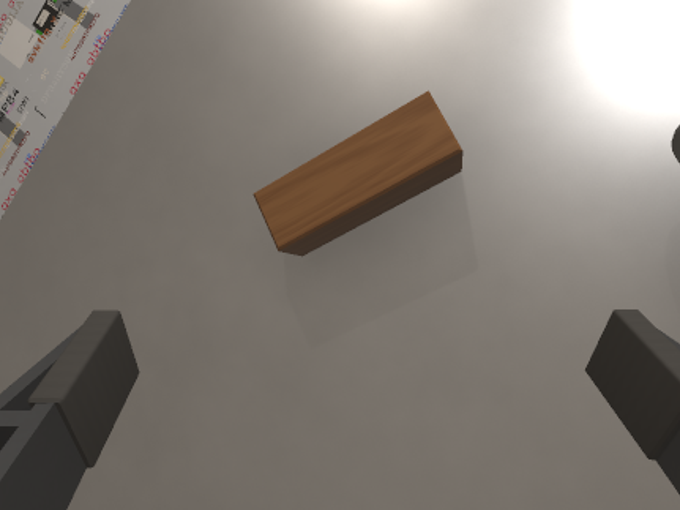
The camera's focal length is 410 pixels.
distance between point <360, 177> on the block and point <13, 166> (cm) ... 135.8
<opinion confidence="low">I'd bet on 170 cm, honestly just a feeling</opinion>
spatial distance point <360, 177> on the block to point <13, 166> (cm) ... 135.8
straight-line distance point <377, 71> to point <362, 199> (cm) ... 9.2
